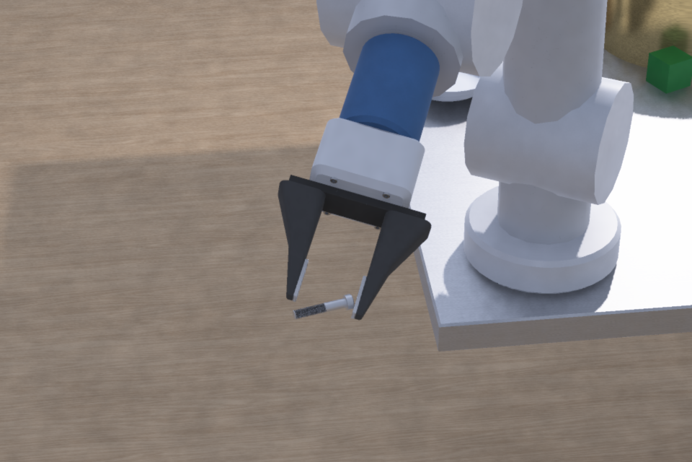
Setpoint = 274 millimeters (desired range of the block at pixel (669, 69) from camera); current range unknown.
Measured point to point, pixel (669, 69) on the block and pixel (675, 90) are 31 millimeters apart.
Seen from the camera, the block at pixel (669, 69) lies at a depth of 1523 millimeters.
